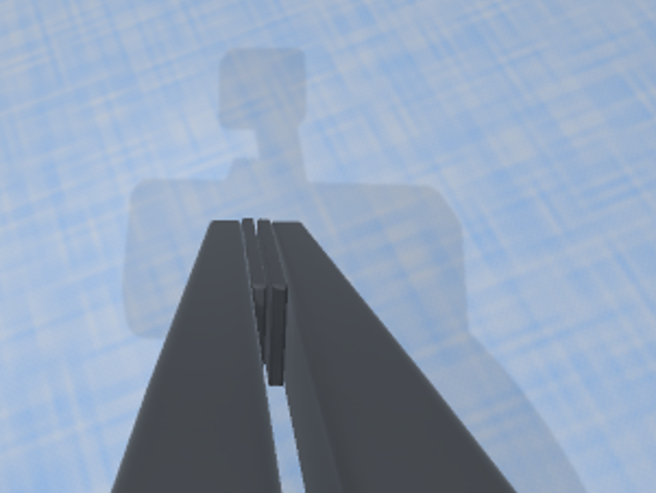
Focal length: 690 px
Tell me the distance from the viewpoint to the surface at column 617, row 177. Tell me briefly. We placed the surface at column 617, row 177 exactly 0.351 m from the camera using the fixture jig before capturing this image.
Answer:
The camera is 0.351 m from the surface at column 617, row 177.
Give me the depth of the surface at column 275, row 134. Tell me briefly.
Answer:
0.348 m.
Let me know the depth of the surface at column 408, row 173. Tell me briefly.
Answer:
That's 0.345 m.
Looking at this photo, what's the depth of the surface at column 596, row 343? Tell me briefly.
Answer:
The camera is 0.326 m from the surface at column 596, row 343.
